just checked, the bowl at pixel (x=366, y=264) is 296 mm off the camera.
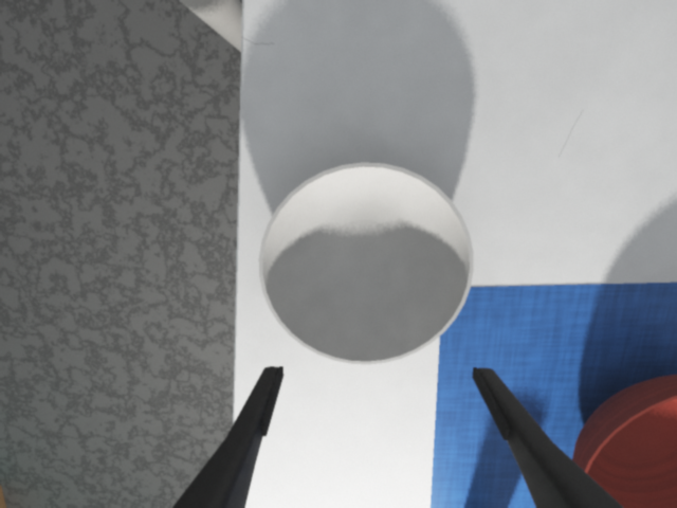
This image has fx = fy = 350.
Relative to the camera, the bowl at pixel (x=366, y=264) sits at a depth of 296 mm.
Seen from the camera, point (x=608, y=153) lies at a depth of 268 mm.
